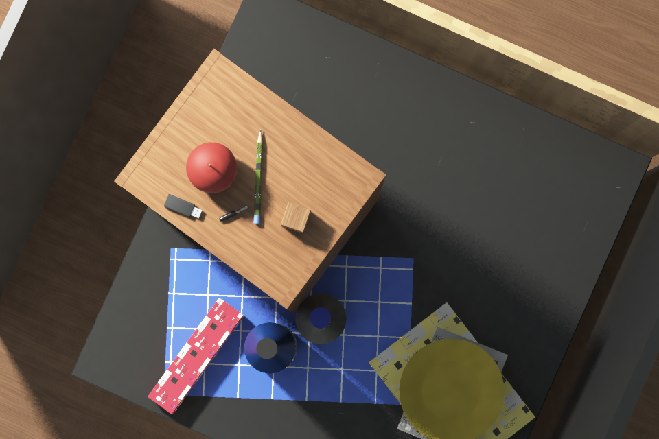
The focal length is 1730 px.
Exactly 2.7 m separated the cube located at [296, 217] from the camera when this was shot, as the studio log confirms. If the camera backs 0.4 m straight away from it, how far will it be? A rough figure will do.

Going by the figure you gave, it's 3.1 m.

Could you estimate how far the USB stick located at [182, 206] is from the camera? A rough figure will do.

2.7 m.

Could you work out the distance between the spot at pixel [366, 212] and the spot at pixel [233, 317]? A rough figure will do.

Straight line: 0.3 m.

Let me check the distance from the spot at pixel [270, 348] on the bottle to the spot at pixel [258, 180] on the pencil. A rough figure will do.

It comes to 0.3 m.

